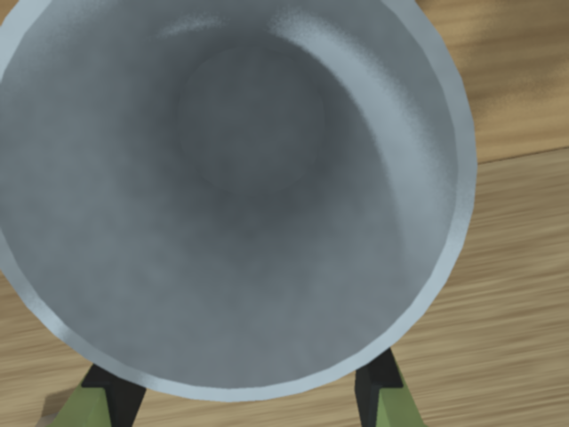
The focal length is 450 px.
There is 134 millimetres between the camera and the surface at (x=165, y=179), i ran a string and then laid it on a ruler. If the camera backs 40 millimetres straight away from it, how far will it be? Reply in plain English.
Going by the figure you gave, it's 174 millimetres.
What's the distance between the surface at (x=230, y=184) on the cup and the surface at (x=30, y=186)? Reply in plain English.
83 millimetres
